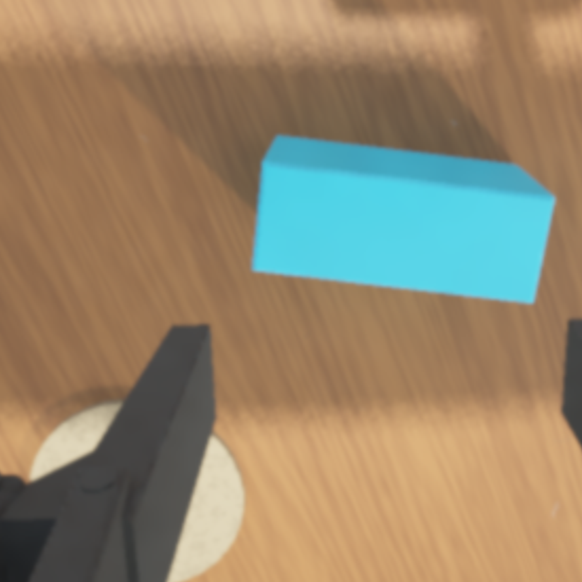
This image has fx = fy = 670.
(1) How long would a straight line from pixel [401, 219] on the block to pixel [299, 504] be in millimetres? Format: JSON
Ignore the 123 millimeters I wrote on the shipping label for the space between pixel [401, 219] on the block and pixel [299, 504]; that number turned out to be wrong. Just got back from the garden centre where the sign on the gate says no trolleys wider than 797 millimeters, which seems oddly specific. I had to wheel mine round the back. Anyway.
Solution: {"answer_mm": 168}
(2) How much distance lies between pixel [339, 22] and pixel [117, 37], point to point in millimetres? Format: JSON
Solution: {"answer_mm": 87}
